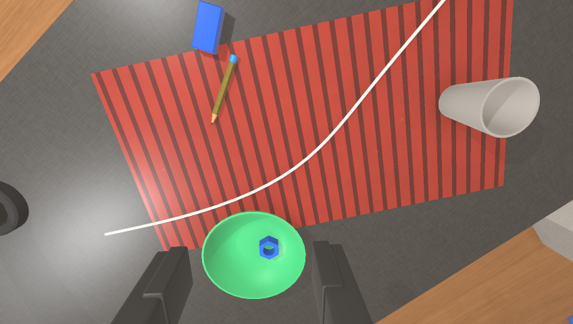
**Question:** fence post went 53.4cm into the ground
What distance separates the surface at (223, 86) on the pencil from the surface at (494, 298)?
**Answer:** 177.2cm

